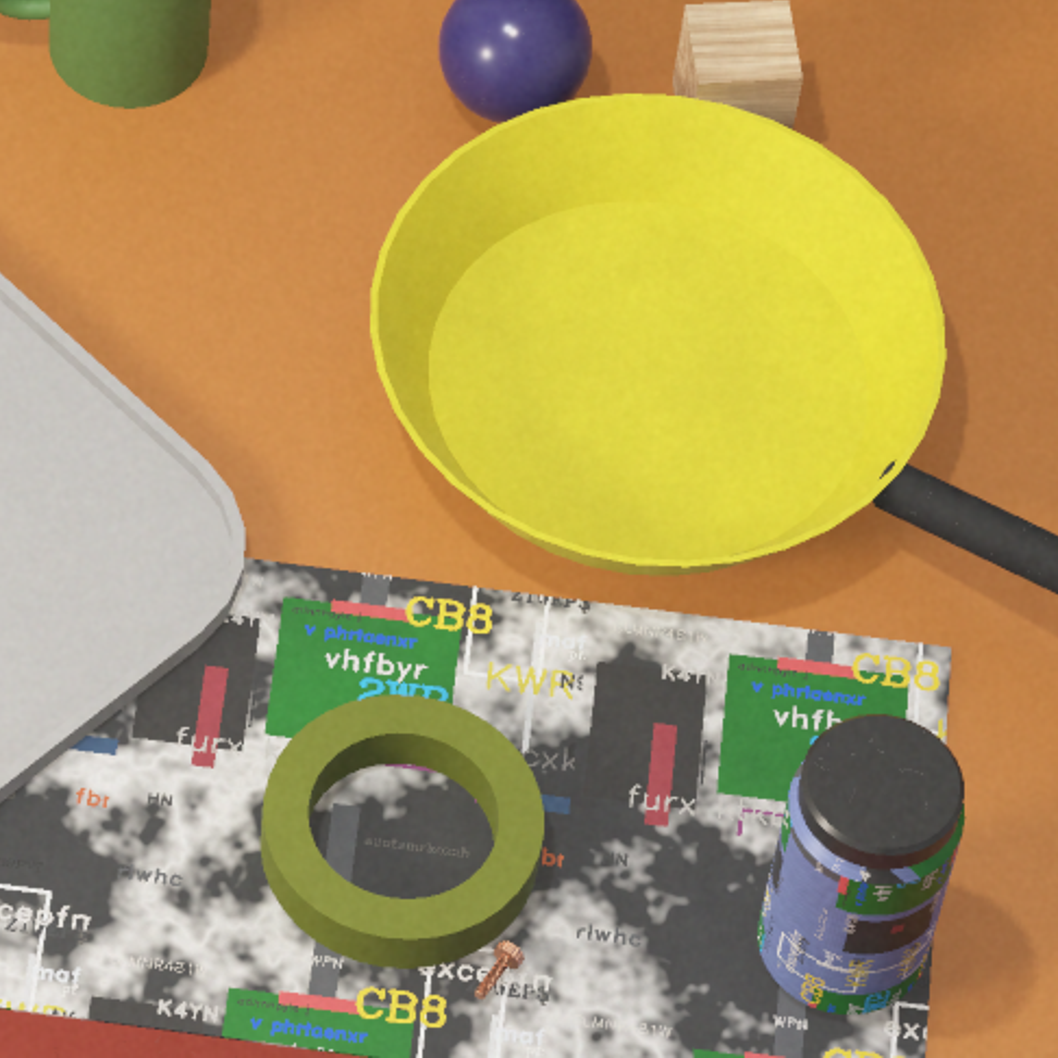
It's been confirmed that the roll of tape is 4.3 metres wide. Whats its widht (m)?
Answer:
That 4.3 metres doesn't fit this picture. I'd estimate 0.1 metres.
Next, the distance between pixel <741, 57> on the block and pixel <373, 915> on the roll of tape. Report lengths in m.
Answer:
0.4 metres
